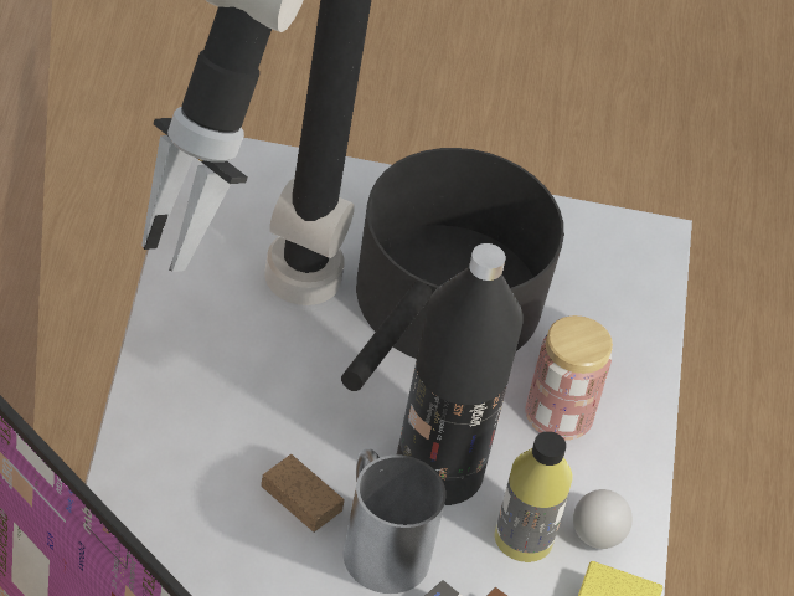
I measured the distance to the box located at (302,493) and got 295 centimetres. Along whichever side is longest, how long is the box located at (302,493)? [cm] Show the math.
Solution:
Distance ≈ 295.0 cm, as given
Endpoints: (273, 467), (332, 518)
Span in the image = √((332 - 273)² + (518 - 467)²) = 78 px
Focal length ≈ 2640 px
Real span = distance × span in the image / focal length = 295.0 × 78 / 2640 = 8.7 cm
